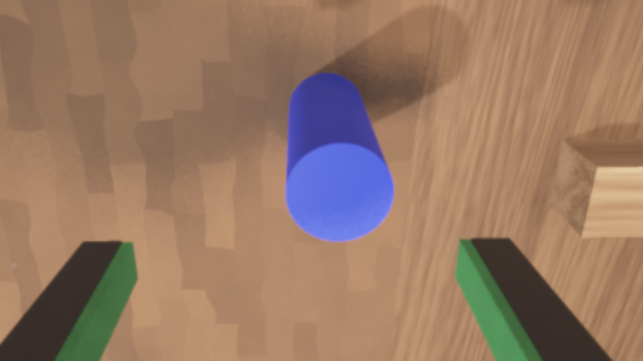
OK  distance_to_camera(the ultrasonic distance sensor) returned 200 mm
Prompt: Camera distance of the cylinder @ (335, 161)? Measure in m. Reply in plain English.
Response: The z-distance from the camera to the cylinder @ (335, 161) is 0.165 meters.

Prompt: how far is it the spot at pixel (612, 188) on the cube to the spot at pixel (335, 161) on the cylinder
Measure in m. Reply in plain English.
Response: From the spot at pixel (612, 188) on the cube to the spot at pixel (335, 161) on the cylinder it is 0.136 meters.

